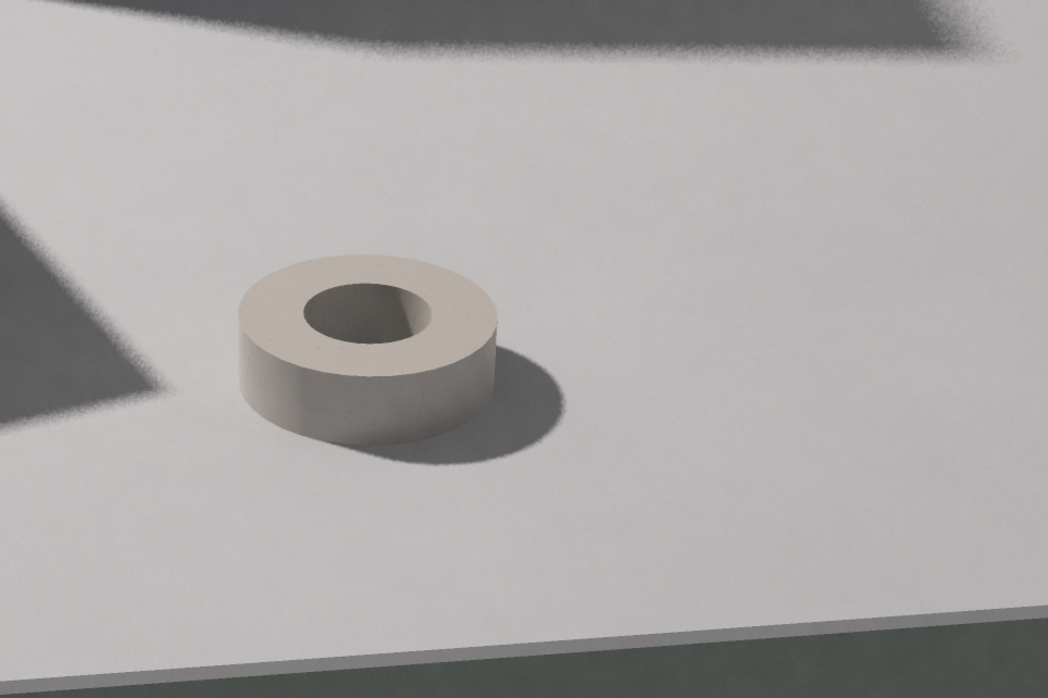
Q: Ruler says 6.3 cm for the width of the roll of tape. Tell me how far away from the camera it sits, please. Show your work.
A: Physical size ≈ 6.3 cm (as stated)
Edges: (238, 350), (495, 350)
Apparent size = 495 - 238 = 257 px
Focal length ≈ 2670 px
Distance from the camera = focal length · physical size / apparent size = 2670 · 6.3 / 257 = 65.5 cm
